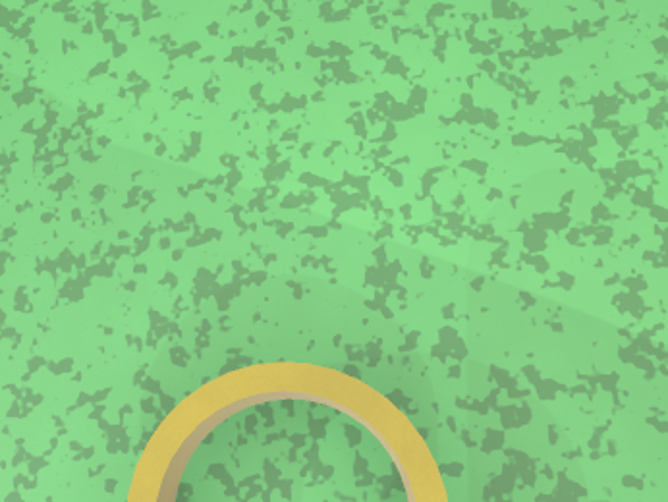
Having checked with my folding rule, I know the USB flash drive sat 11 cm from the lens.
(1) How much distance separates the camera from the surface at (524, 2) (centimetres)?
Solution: 26.8 cm
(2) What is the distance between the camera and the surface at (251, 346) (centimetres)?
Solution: 22.9 cm
